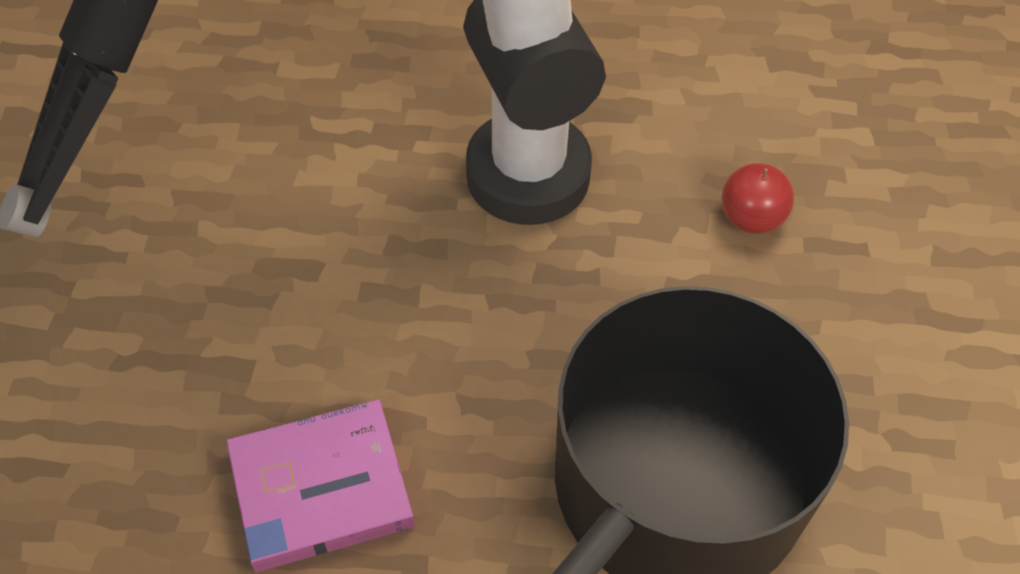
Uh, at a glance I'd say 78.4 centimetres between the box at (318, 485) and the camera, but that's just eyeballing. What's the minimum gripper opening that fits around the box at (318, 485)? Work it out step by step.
Distance ~ 87.3 cm
Edge pixels: (240, 506), (397, 461)
Apparent size = sqrt((397 - 240)**2 + (506 - 461)**2) = 163 px
Focal length ~ 1170 px
Real size = distance * apparent size / focal length = 87.3 * 163 / 1170 = 12.2 cm
